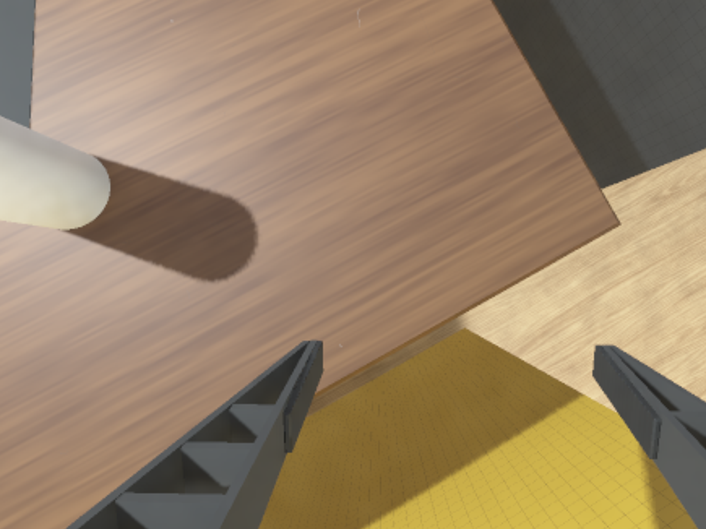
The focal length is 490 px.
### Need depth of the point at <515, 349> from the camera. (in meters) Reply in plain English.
The z-distance from the camera to the point at <515, 349> is 1.016 metres.

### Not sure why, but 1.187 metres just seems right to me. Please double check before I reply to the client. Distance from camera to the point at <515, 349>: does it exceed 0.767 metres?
yes

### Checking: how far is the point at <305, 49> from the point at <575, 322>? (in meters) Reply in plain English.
Between the point at <305, 49> and the point at <575, 322>, the distance is 0.97 metres.

